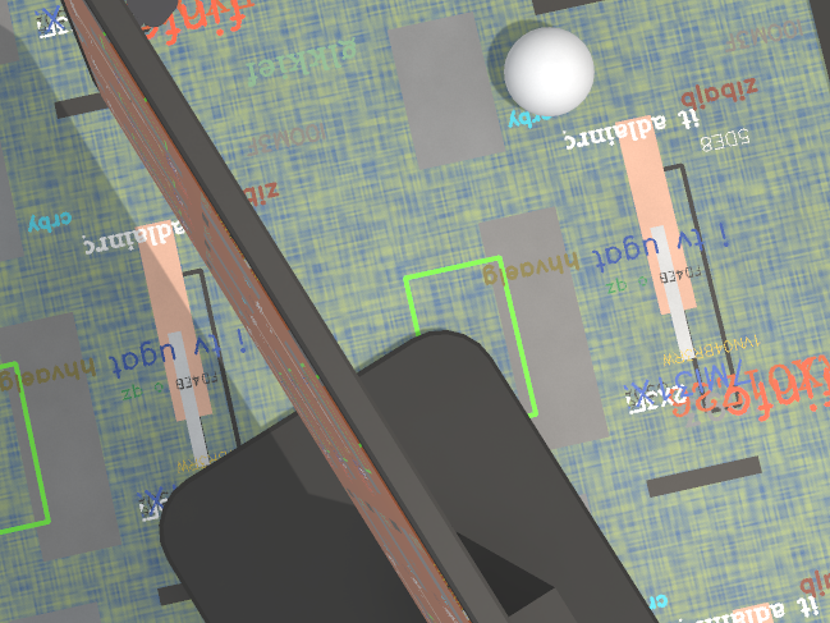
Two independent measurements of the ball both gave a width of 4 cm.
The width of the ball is 4 cm.
